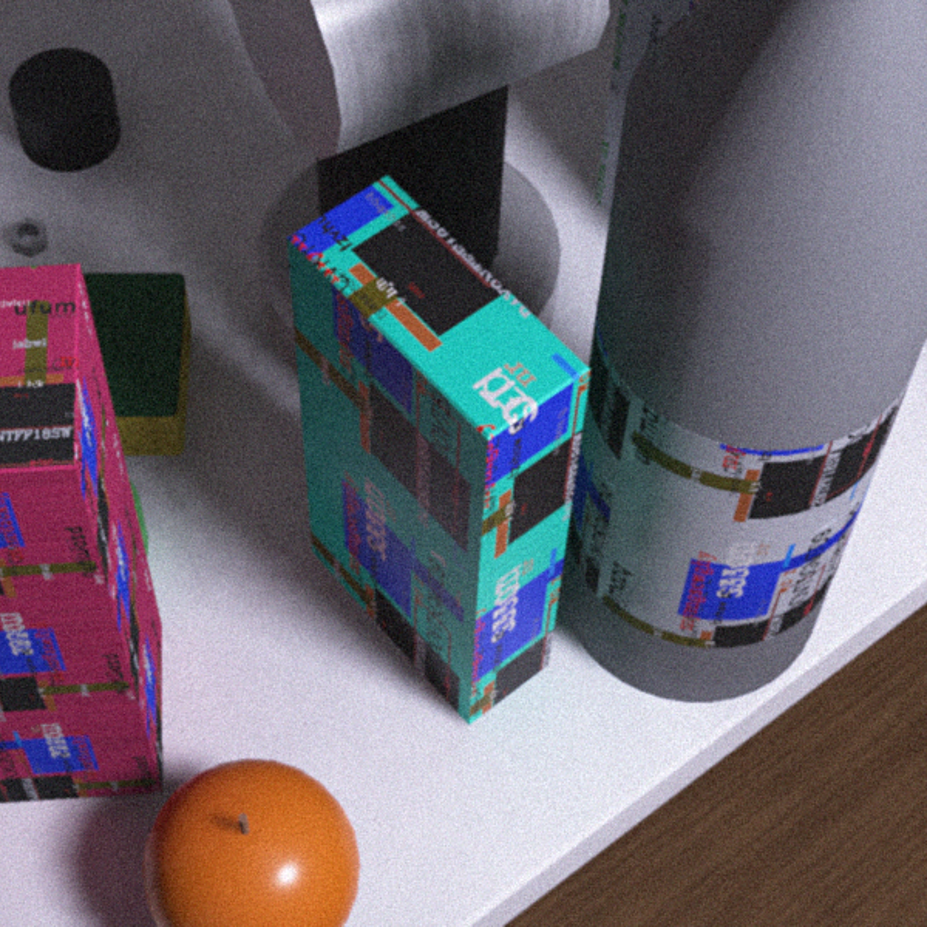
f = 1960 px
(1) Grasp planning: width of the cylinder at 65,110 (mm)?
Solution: About 39 millimeters
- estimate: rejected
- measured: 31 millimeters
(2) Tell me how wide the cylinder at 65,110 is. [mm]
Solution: 31 millimeters
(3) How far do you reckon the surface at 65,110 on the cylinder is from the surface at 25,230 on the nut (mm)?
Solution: About 39 millimeters
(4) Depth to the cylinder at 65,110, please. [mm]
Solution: About 598 millimeters
